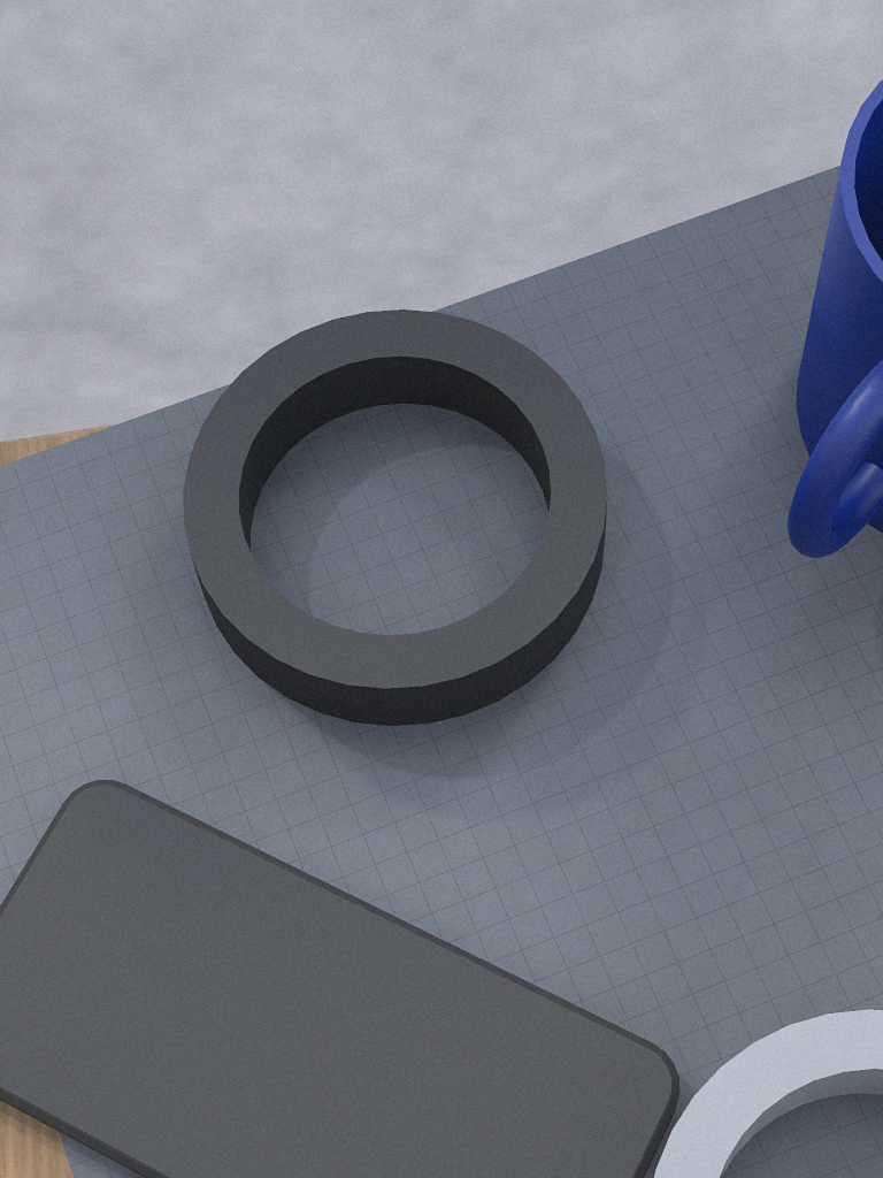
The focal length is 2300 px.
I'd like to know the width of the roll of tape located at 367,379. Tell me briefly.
Somewhere near 10cm.
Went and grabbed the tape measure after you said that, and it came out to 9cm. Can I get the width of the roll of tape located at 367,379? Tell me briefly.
Using the given value, 9cm.
